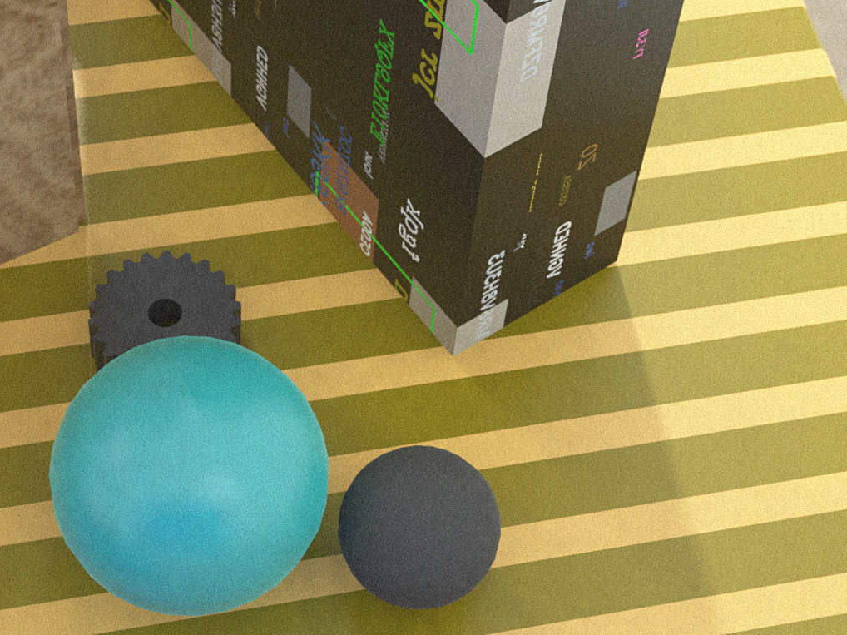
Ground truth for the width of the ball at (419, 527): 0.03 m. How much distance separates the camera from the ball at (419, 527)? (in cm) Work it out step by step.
True span ≈ 3.0 cm, as given
Edges: (339, 527), (500, 527)
Span in pixels = 500 - 339 = 161 px
Focal length ≈ 2150 px
Depth = focal length * true span / span in pixels = 2150 * 3.0 / 161 = 40.1 cm
